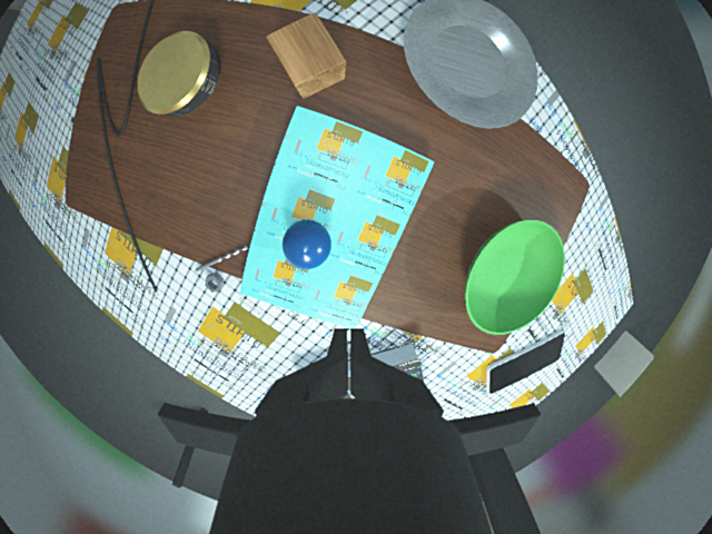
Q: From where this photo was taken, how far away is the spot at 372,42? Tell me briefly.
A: 0.192 meters.
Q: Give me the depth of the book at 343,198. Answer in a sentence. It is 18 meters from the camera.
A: 18 meters can't be right. It looks like about 0.235 meters.
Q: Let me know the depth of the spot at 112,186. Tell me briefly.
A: 0.22 meters or so.
